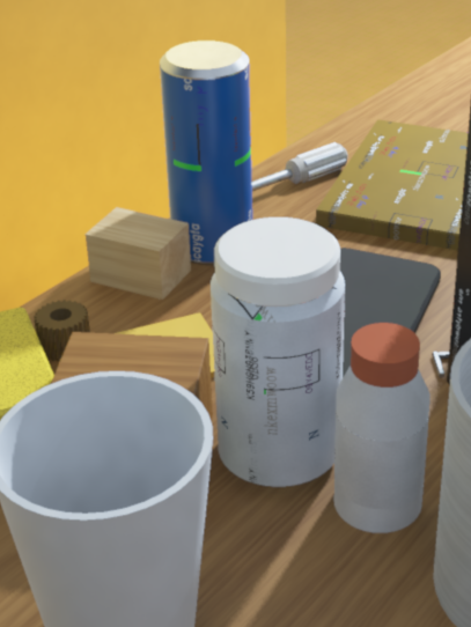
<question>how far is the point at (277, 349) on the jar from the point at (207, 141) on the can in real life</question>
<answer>21 cm.</answer>
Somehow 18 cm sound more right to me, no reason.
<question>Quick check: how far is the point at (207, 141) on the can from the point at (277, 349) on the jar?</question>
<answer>21 cm.</answer>
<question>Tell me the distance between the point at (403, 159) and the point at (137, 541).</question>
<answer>48 cm.</answer>
